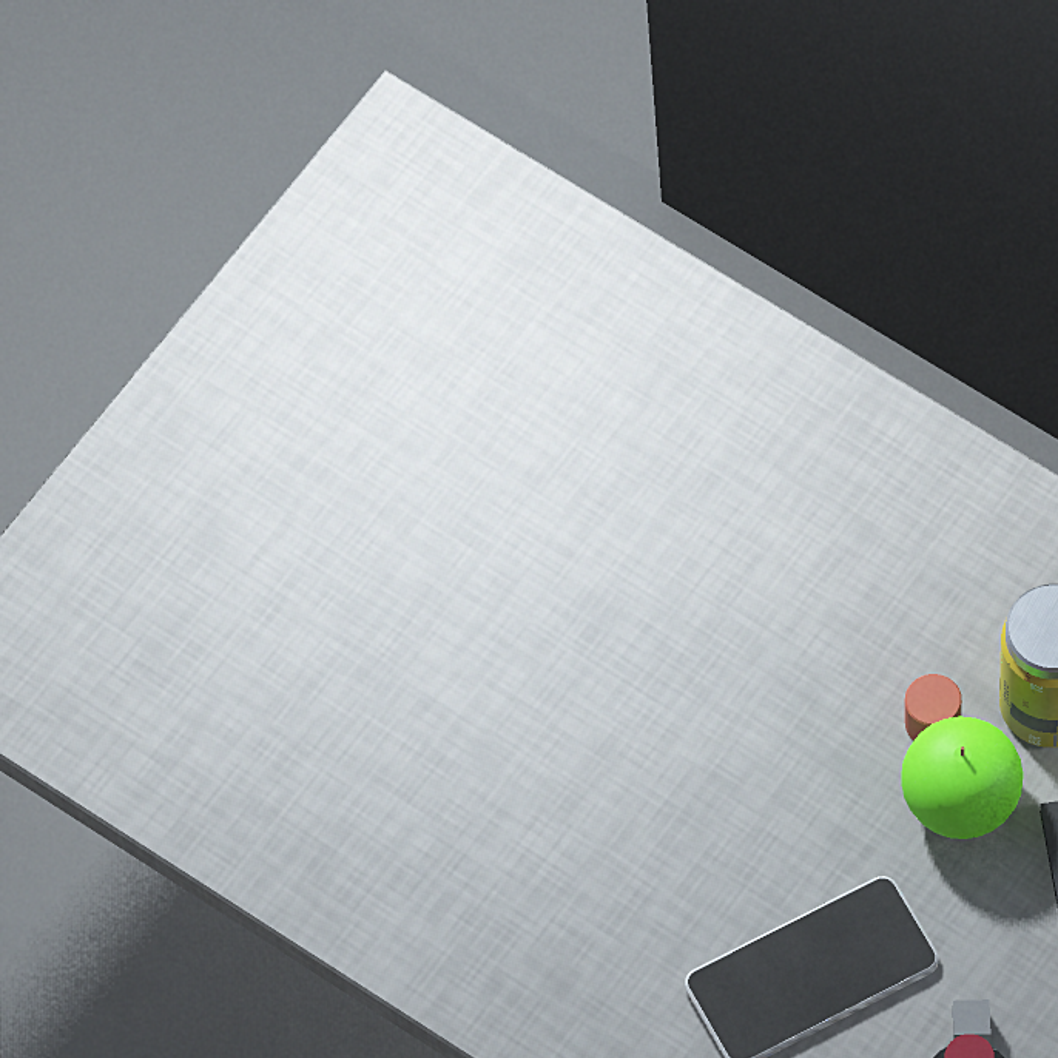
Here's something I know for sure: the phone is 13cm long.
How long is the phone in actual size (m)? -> 0.13 metres
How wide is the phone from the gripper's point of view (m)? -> ~0.06 metres
